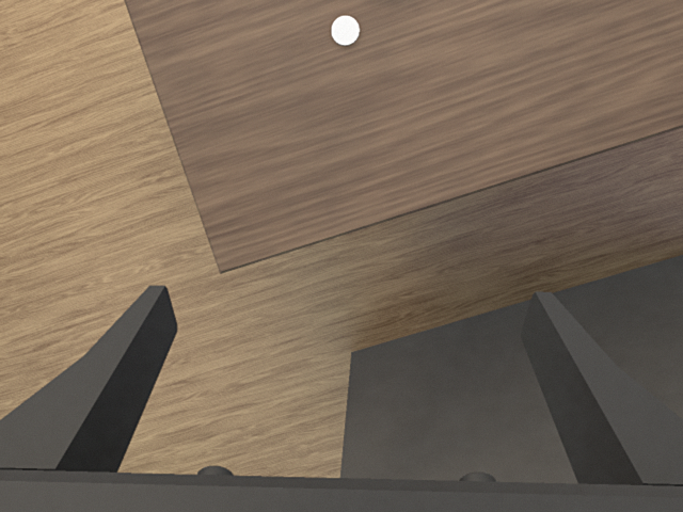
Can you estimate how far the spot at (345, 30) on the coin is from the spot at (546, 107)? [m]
About 0.162 metres.
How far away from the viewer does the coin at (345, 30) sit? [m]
About 0.339 metres.
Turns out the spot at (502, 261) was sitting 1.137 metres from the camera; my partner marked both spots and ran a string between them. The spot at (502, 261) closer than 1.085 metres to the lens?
No.
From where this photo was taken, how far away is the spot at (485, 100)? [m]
About 0.366 metres.
